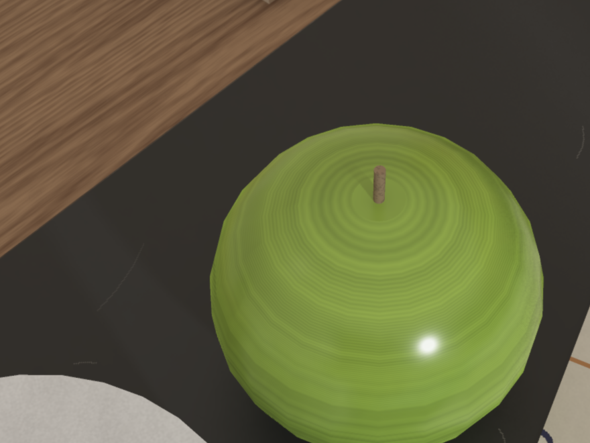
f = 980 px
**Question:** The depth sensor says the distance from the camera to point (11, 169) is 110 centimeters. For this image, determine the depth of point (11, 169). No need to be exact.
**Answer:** 110 centimeters

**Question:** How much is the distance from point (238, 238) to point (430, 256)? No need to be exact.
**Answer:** 3 centimeters

